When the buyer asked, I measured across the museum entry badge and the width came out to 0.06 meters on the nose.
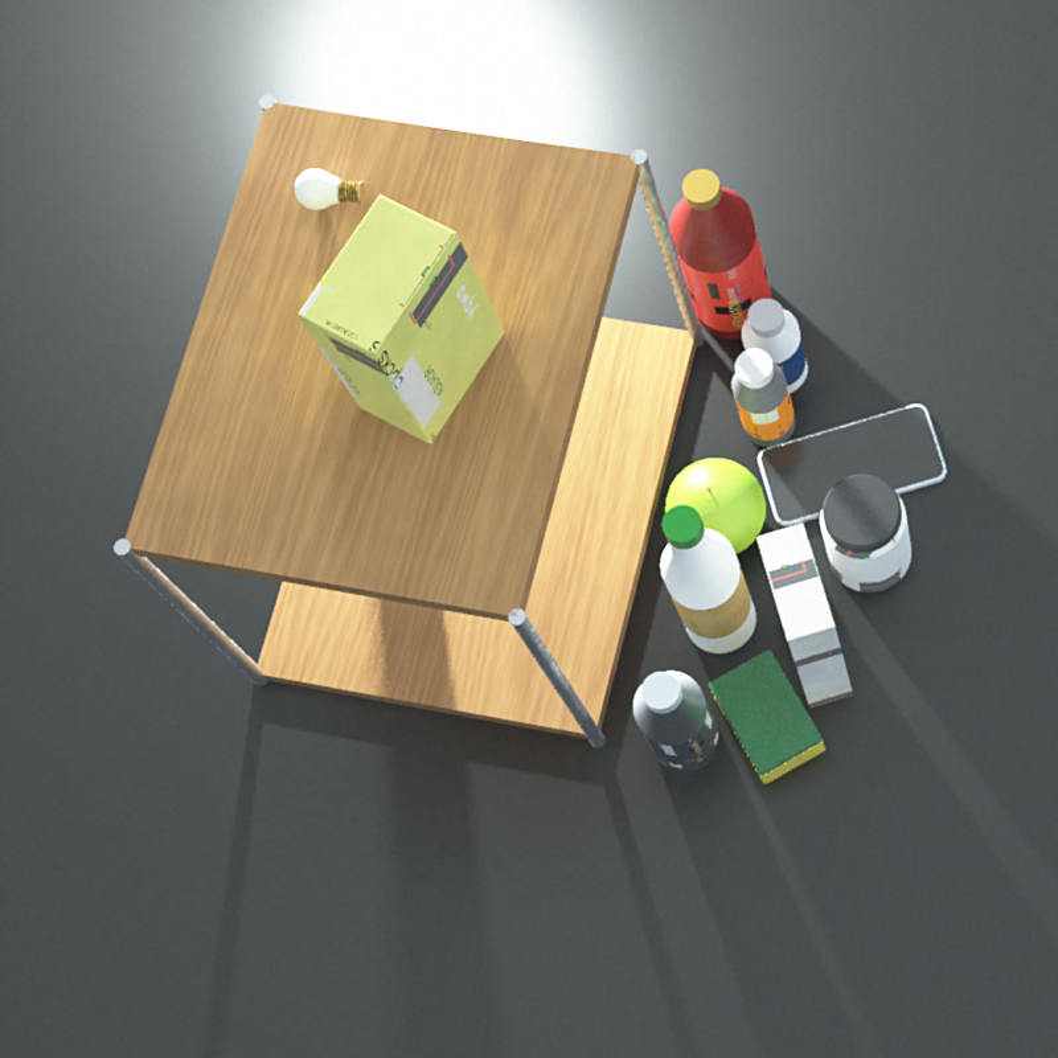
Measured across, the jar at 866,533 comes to 0.06 meters.
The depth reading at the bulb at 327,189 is 1.8 meters.
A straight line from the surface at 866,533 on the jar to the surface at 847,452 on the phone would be 0.15 meters long.
